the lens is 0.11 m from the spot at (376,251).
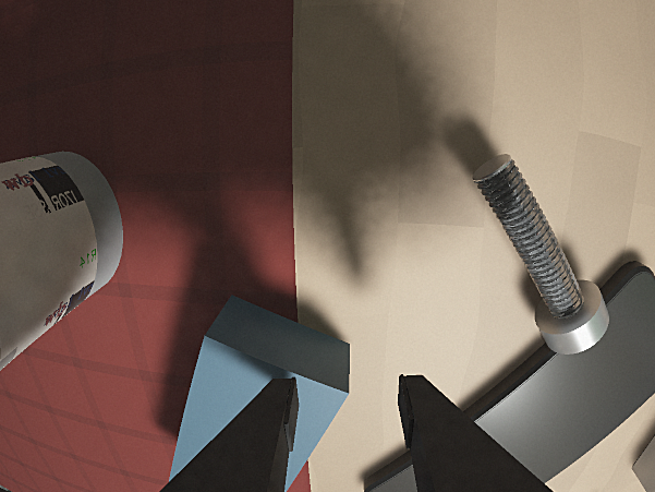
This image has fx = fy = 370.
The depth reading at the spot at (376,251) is 0.11 m.
